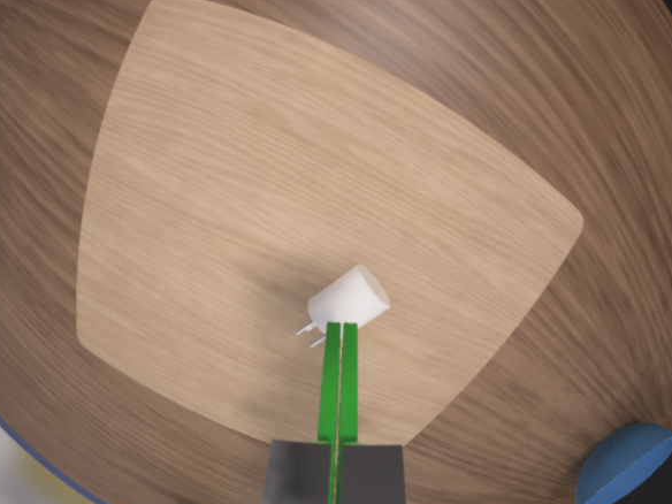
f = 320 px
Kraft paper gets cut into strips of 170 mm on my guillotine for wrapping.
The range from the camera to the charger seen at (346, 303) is 177 mm.
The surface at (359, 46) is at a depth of 152 mm.
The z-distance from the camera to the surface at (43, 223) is 195 mm.
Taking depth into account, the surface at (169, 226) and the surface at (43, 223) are 146 mm apart.
